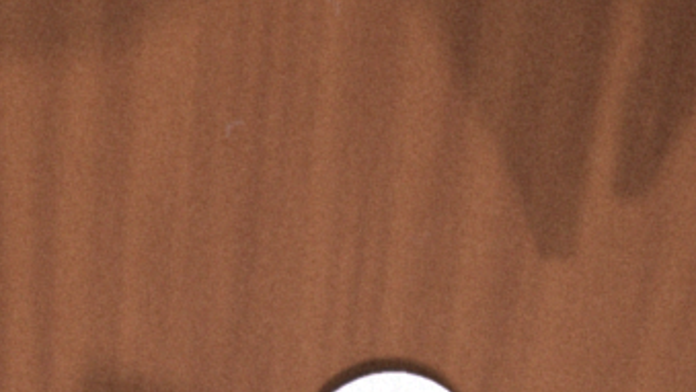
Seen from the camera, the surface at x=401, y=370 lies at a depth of 12 cm.
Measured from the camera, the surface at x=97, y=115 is 11 cm away.
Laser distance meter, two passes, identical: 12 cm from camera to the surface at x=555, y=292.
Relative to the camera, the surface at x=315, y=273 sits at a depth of 12 cm.
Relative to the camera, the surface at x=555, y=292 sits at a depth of 12 cm.
